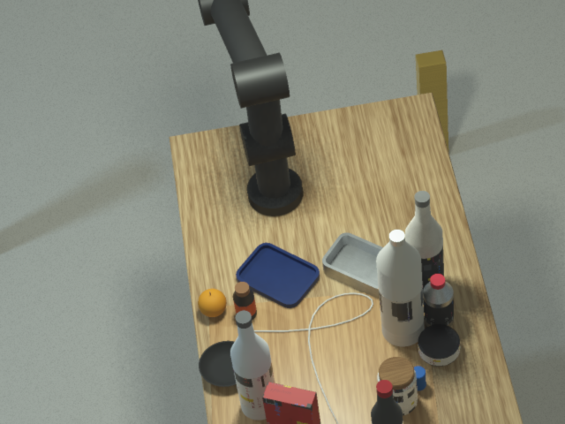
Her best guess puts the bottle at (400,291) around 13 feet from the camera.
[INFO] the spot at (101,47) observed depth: 17.9 feet
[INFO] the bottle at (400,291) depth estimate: 11.1 feet
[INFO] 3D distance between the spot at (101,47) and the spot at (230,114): 1.7 feet
